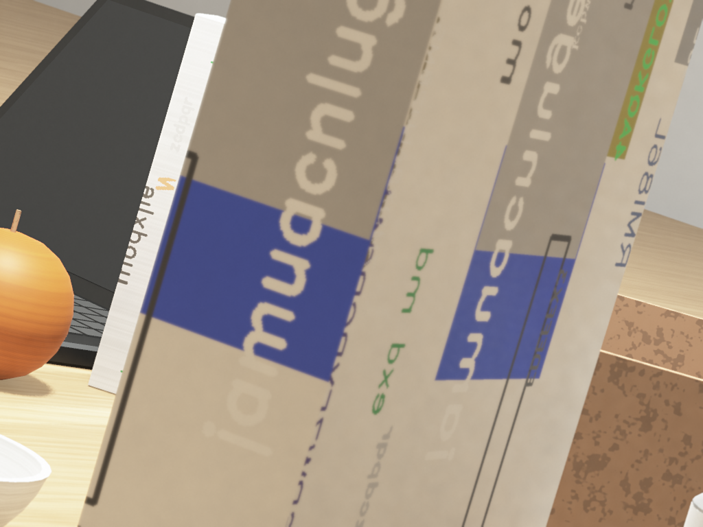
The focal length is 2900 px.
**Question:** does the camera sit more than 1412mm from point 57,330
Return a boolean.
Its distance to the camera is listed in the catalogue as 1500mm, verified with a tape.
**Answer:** True.

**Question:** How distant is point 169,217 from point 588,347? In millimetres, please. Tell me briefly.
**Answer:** Straight line: 210mm.

